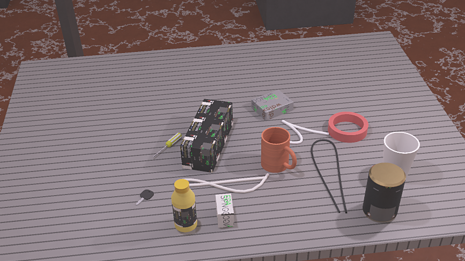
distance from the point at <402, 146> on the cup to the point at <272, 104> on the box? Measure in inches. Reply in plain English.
The direct distance between the point at <402, 146> on the cup and the point at <272, 104> on the box works out to 14.3 in.
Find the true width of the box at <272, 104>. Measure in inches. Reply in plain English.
The true width of the box at <272, 104> is 3.7 in.
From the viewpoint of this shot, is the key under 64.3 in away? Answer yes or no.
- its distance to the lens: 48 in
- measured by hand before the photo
Yes
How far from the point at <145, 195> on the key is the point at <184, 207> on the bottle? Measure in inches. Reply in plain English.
Measured in 3D, the distance from the point at <184, 207> on the bottle to the point at <145, 195> on the key is 6 in.
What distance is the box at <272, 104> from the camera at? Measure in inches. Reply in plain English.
The distance between the lens and the box at <272, 104> is 55.6 in.
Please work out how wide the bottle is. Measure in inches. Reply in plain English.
The width of the bottle is 1.7 in.
